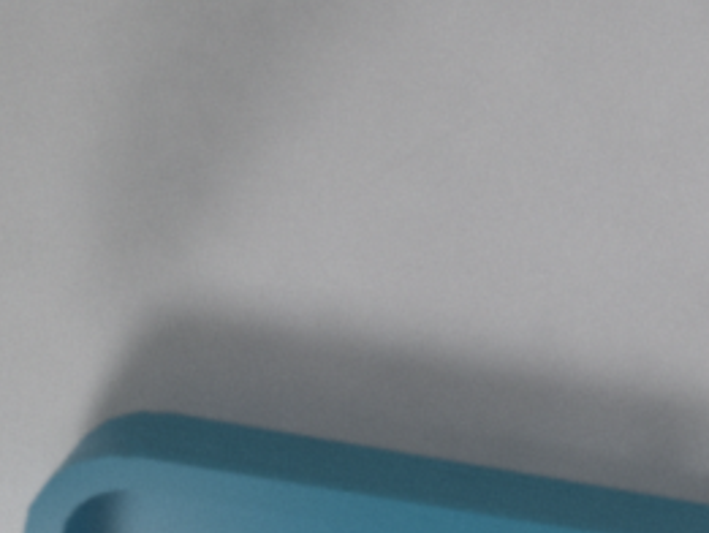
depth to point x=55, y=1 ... 10 centimeters
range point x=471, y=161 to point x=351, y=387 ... 4 centimeters
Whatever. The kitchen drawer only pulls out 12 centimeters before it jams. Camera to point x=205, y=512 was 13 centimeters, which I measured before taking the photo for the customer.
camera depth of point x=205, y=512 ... 13 centimeters
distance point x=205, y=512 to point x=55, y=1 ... 8 centimeters
